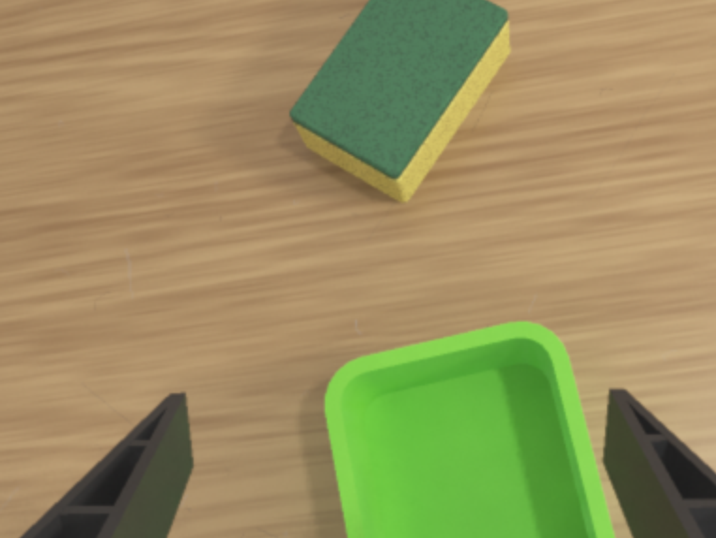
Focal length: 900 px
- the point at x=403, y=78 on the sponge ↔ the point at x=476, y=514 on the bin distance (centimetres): 19.2
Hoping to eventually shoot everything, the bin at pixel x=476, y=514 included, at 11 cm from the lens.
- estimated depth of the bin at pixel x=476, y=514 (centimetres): 37.1
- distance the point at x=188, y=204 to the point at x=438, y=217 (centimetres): 12.2
